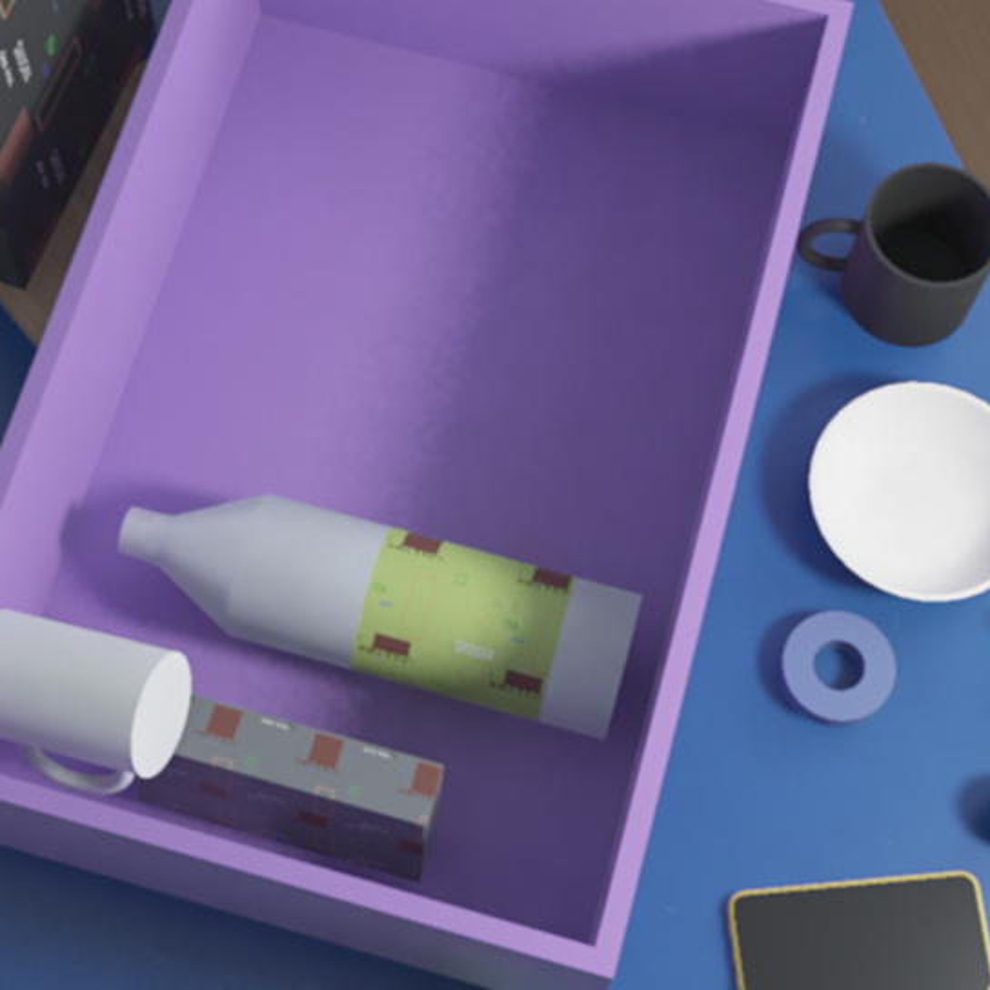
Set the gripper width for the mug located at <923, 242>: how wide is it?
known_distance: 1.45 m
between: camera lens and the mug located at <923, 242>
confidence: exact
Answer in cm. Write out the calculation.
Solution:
Depth = 145.0 cm (from the question)
Opposite edges: (847, 306), (986, 189)
Size in the image = sqrt((986 - 847)^2 + (306 - 189)^2) = 182 px
Focal length: about 2270 px
Physical size = depth * size in the image / focal length = 145.0 * 182 / 2270 = 11.6 cm
